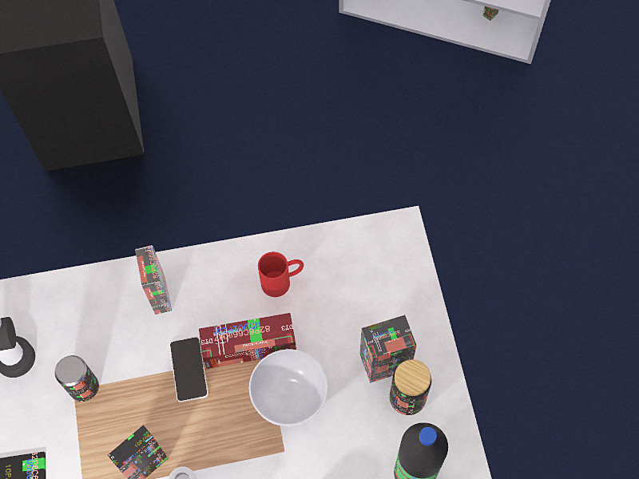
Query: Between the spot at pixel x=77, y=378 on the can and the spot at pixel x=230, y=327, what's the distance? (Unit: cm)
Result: The segment joining the spot at pixel x=77, y=378 on the can and the spot at pixel x=230, y=327 has a length of 33 centimetres.
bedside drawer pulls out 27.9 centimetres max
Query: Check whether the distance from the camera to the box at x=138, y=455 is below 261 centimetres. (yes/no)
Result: Yes
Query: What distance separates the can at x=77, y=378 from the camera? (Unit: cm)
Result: Along the camera's viewing axis, the can at x=77, y=378 is 194 centimetres out.
